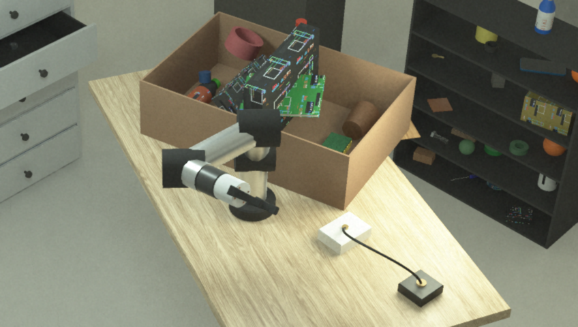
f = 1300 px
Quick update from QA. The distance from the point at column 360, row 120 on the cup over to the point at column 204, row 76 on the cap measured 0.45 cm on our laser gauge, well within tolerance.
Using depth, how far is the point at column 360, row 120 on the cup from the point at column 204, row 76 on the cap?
It looks closer to 0.45 meters, so I'd double-check that 0.45 cm.
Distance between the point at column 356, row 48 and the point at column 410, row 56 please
0.92 meters
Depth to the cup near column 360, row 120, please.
3.4 meters
